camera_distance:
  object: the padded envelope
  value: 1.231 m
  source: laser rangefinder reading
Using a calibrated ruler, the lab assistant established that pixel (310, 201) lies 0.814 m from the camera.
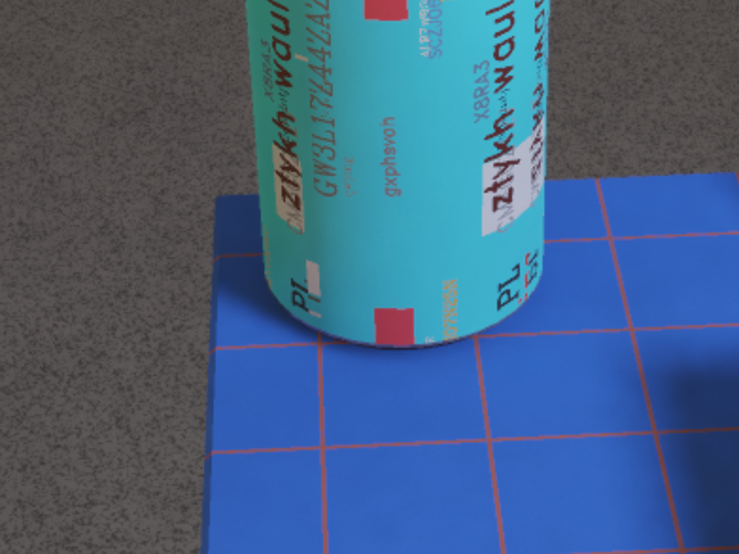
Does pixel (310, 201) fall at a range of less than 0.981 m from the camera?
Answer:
yes
